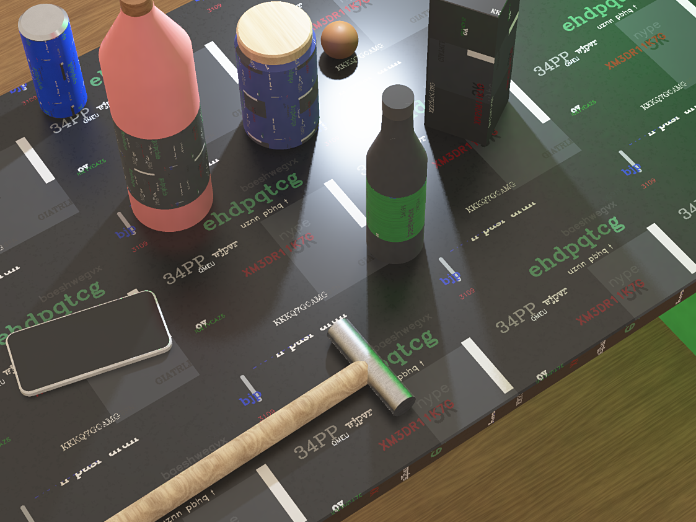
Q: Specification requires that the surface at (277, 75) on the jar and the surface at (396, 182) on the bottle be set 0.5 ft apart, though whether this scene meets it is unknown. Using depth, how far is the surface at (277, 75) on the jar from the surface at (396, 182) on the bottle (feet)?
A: 0.6
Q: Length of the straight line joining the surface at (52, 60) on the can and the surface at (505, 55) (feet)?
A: 1.6
